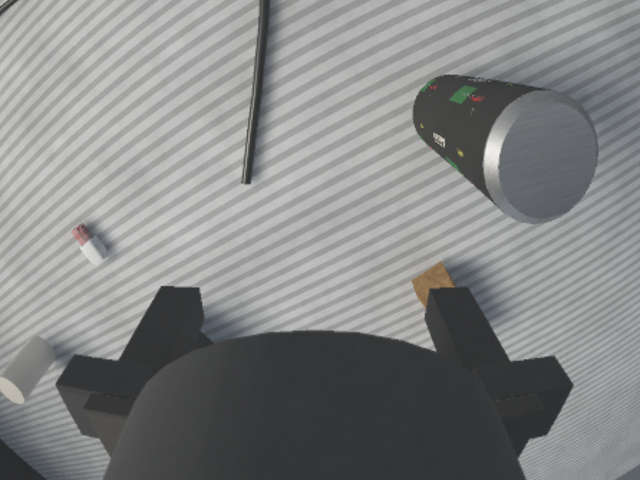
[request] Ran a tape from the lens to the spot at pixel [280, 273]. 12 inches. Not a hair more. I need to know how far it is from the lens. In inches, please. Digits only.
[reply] 12
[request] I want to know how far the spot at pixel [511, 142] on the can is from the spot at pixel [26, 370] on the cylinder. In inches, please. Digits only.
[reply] 16.9
